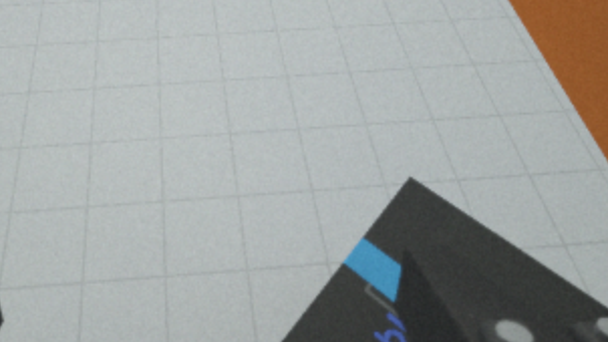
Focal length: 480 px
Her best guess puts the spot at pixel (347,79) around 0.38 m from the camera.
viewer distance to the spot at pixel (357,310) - 0.13 m.
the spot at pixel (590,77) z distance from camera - 1.65 m.
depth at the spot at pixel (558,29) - 1.74 m.
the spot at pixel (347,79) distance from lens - 0.28 m.
